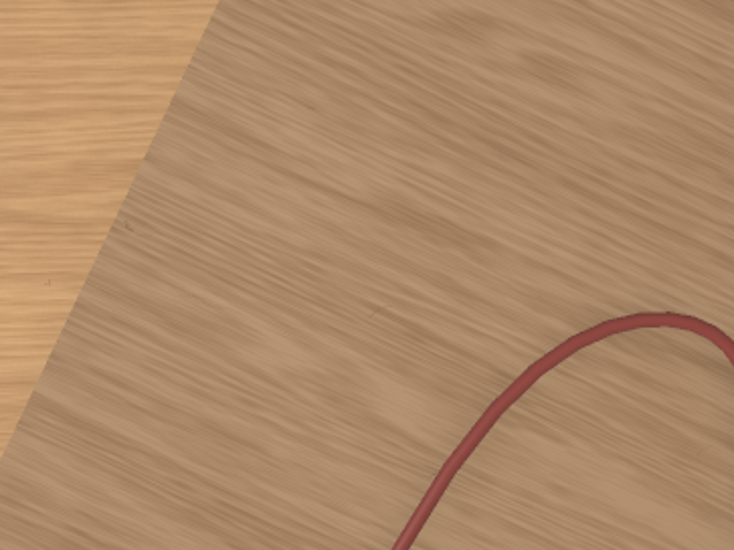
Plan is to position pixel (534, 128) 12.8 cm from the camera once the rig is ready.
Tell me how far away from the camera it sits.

approximately 23.3 cm

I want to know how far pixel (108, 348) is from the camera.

approximately 24.6 cm

